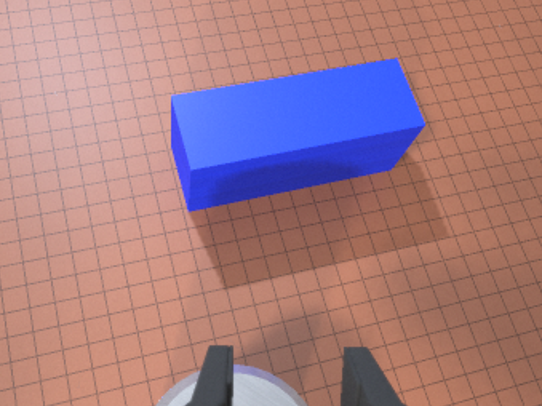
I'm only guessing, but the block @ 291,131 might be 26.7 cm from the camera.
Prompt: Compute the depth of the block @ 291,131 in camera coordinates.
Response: 33.9 cm

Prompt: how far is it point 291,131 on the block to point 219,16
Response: 15 cm

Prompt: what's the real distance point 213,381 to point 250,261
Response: 25.1 cm

